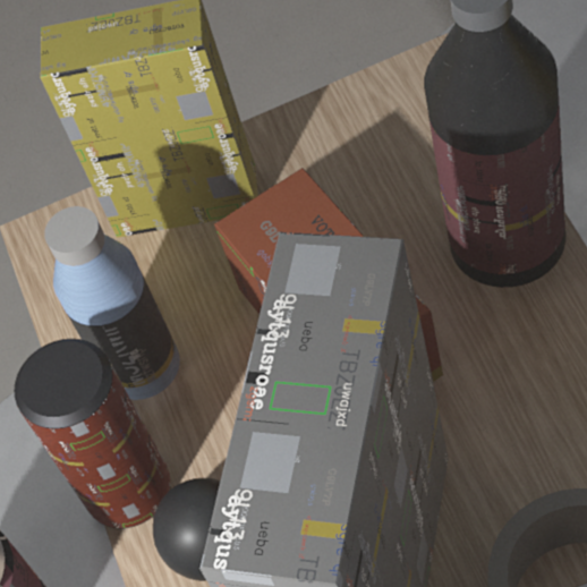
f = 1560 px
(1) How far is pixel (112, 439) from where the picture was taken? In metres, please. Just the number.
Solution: 0.815
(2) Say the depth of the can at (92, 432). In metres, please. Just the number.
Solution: 0.799
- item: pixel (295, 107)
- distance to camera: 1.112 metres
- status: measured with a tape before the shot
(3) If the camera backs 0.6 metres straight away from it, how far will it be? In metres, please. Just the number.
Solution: 1.712
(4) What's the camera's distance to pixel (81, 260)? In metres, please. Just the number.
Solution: 0.887
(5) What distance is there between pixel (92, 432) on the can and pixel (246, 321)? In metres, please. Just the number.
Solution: 0.196
